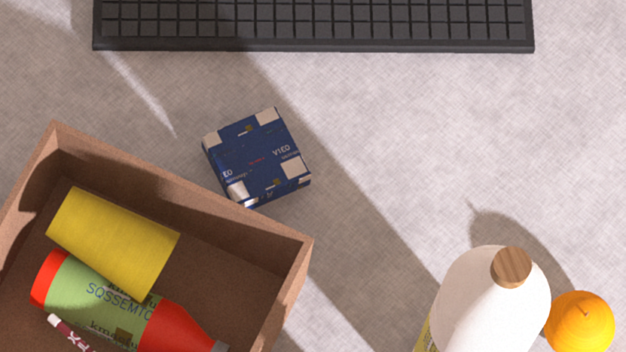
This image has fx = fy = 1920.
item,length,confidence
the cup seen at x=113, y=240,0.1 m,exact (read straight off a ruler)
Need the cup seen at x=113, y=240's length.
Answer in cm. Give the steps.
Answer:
Real span ≈ 10.0 cm (from the question)
No estimate is needed, so the answer is 10.0 cm.
